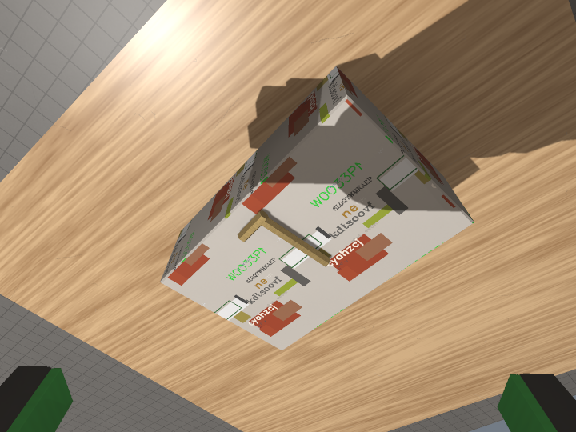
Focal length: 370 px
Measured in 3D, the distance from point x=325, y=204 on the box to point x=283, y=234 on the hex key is 21 mm.
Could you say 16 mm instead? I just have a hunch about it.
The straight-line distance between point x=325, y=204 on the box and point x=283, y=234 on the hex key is 21 mm.
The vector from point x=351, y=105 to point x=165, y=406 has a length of 303 mm.
